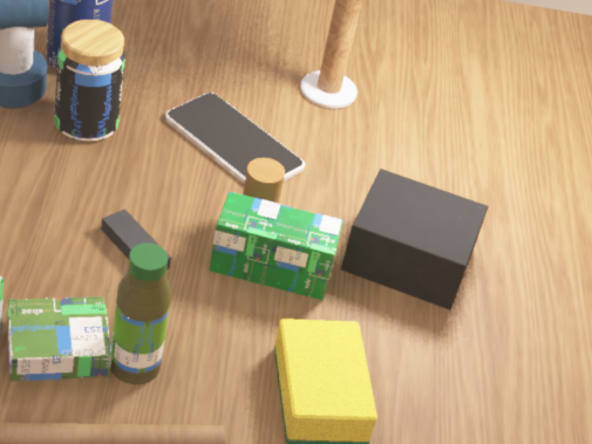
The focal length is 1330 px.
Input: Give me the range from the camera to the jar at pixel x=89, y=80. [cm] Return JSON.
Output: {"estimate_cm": 126.9}
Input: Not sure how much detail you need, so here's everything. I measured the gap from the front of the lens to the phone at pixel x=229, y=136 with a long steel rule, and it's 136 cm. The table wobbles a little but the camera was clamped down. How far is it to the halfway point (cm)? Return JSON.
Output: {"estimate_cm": 68}
